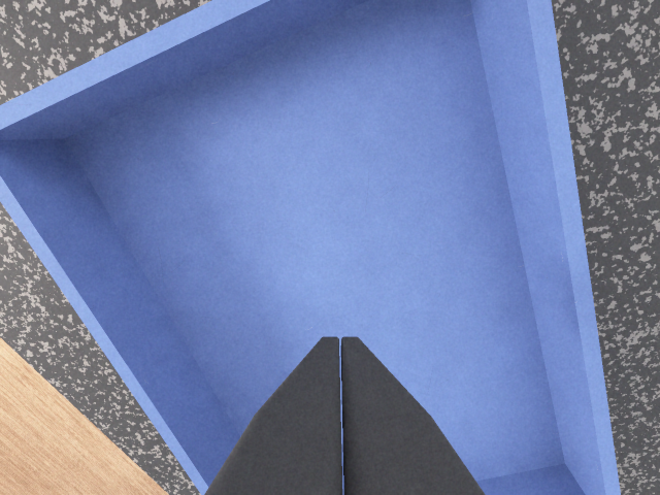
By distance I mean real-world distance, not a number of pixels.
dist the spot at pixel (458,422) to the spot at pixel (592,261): 0.128 m
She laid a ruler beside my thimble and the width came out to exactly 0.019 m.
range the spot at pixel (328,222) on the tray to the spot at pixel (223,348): 0.106 m
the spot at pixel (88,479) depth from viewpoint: 1.415 m
